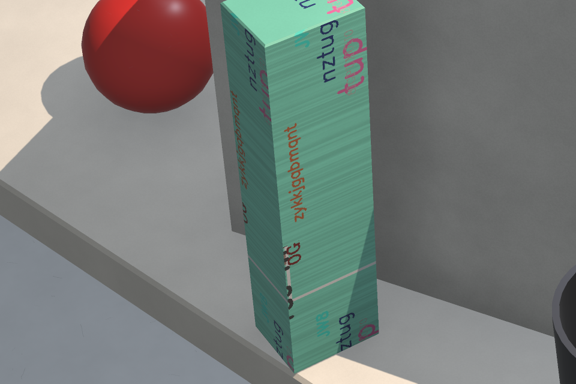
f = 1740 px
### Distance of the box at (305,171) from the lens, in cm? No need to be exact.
75 cm

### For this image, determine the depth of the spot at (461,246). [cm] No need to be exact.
83 cm

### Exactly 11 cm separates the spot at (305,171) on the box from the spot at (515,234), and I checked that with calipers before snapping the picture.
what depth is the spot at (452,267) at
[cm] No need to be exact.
81 cm

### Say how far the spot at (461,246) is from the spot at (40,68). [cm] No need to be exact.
30 cm

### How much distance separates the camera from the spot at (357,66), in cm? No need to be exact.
71 cm

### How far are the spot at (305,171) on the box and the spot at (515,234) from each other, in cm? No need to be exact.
11 cm

